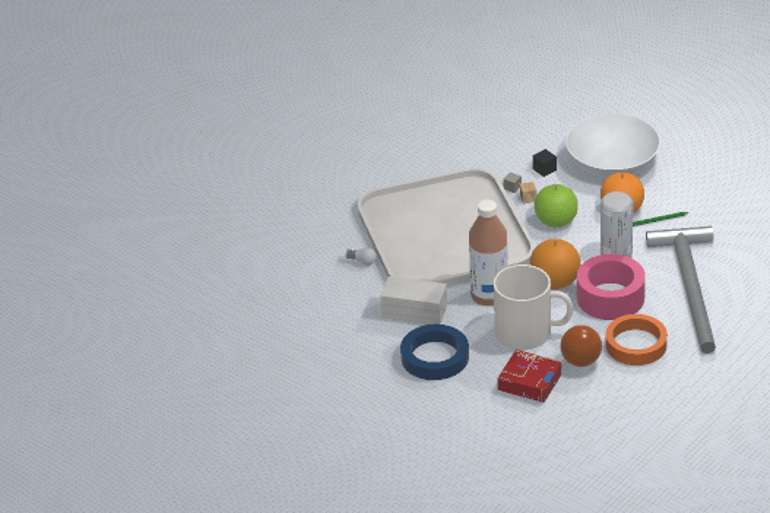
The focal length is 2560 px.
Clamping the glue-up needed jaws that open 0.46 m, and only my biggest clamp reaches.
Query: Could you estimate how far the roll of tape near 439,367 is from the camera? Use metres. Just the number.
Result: 4.03
